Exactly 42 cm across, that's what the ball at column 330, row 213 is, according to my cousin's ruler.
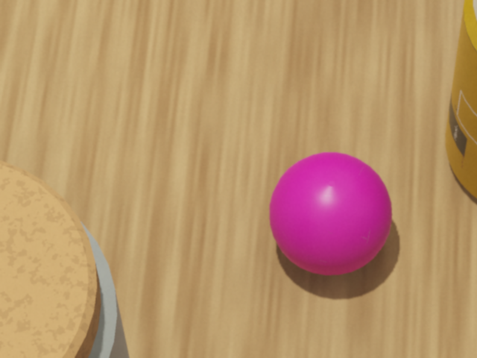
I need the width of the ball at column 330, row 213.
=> That 42 cm doesn't fit this picture. I'd estimate 42 mm.
